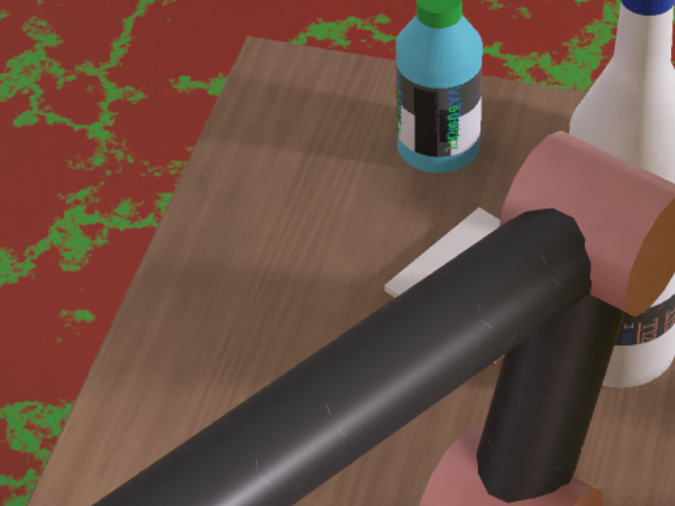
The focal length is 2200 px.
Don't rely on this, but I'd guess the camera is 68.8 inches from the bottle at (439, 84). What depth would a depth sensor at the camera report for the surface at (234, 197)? About 58.9 inches.
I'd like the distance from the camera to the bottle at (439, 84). About 57 inches.
